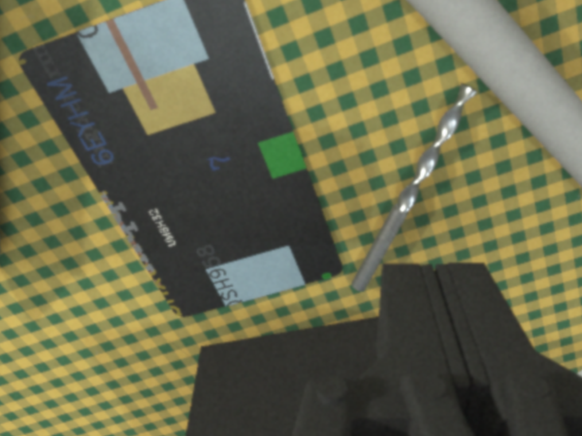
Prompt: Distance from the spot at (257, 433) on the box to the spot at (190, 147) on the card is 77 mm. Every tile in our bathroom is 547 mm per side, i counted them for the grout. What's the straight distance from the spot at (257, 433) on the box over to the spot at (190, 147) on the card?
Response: 77 mm

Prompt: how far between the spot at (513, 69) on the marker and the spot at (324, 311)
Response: ~90 mm

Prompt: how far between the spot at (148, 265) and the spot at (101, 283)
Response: ~17 mm

